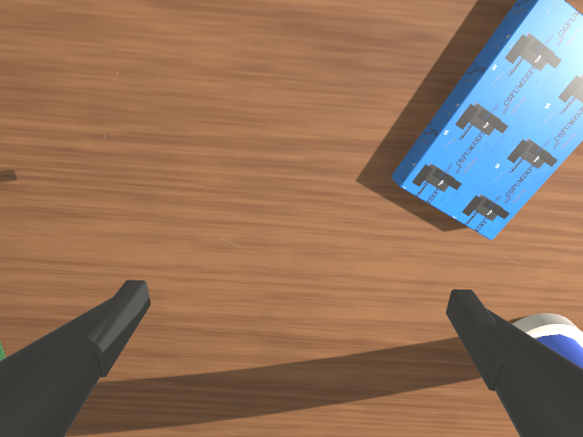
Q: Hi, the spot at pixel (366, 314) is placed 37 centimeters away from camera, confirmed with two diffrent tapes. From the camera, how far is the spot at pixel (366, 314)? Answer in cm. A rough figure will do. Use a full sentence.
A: The scene depth at the spot at pixel (366, 314) is 37 centimeters.
